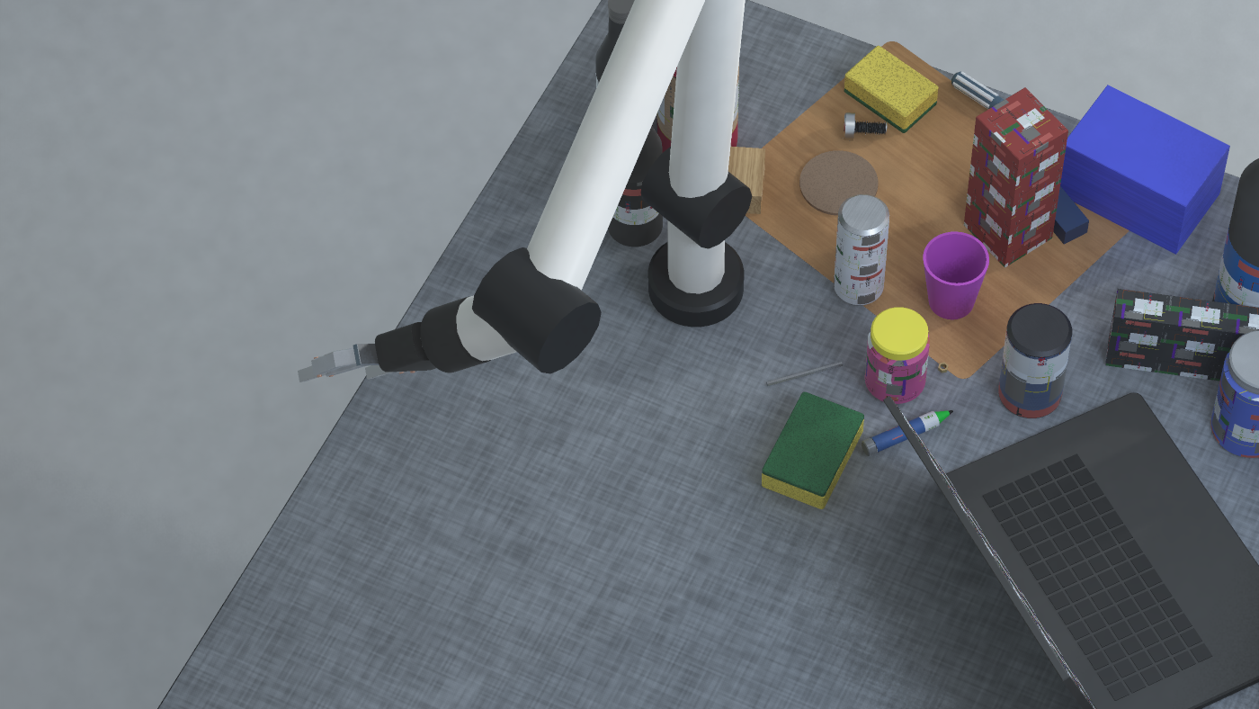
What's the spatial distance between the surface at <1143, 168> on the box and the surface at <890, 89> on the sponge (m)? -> Approximately 0.3 metres.
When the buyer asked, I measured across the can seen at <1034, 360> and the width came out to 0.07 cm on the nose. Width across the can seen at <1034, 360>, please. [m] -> Roughly 0.07 metres. The 0.07 cm figure must have the wrong number or unit.
